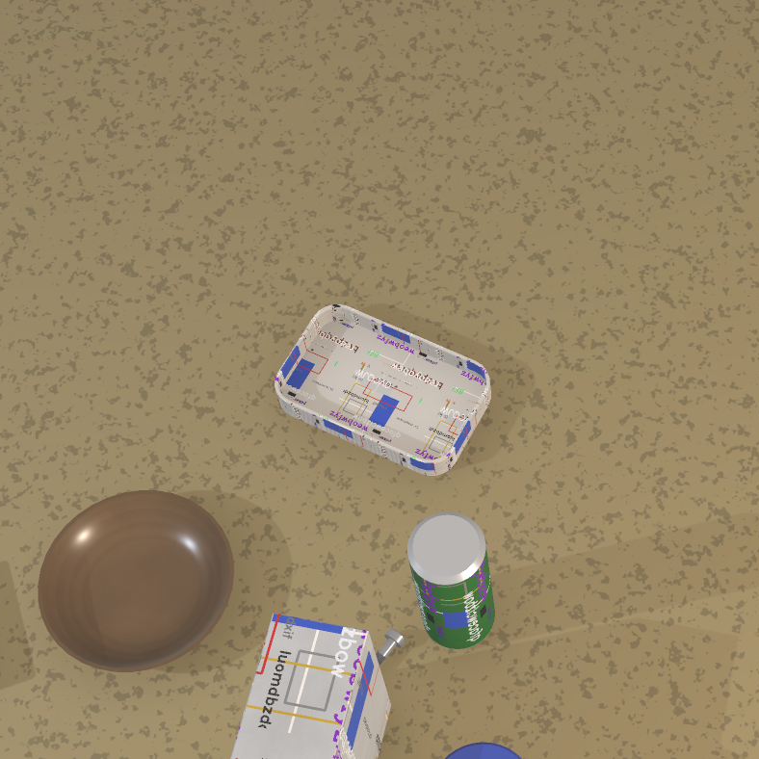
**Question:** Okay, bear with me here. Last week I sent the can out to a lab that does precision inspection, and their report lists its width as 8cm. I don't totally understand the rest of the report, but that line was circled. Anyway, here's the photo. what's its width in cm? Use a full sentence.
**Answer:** The physical width of the can comes out to 8cm.

